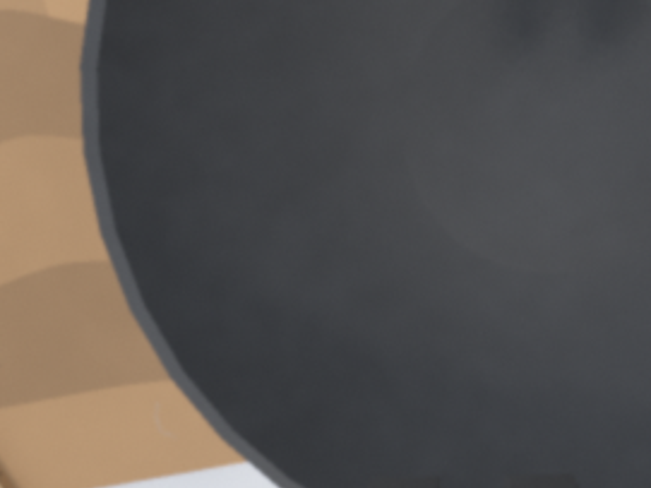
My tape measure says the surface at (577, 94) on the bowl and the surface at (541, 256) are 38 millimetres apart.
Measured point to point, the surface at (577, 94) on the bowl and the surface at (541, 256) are 38 millimetres apart.
